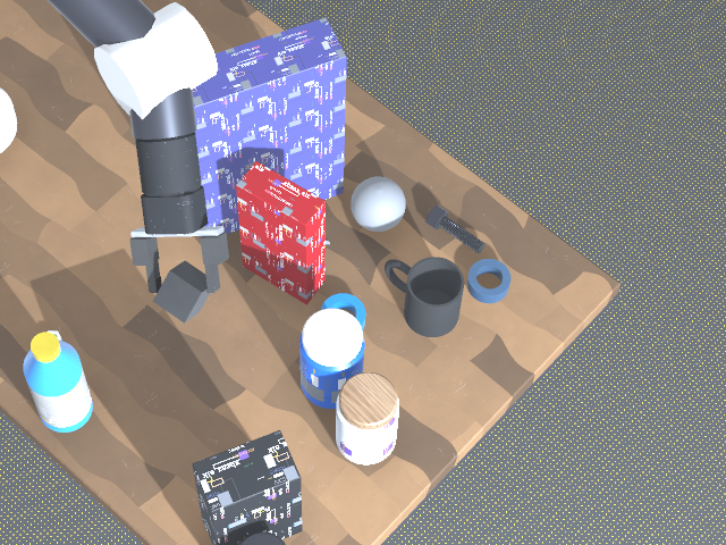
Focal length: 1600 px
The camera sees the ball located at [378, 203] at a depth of 191 centimetres.
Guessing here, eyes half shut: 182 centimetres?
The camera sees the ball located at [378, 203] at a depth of 191 centimetres.
